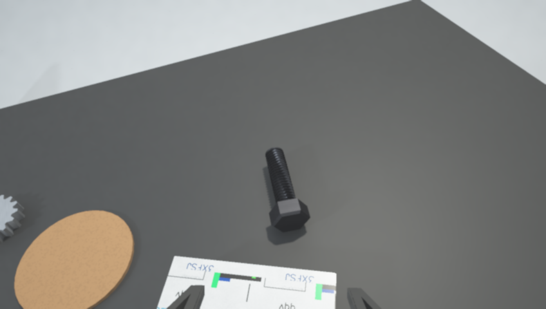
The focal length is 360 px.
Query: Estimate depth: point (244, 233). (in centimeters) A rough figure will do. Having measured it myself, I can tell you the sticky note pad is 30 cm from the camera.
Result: 34
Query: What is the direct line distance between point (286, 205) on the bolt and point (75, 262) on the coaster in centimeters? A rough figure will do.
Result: 20
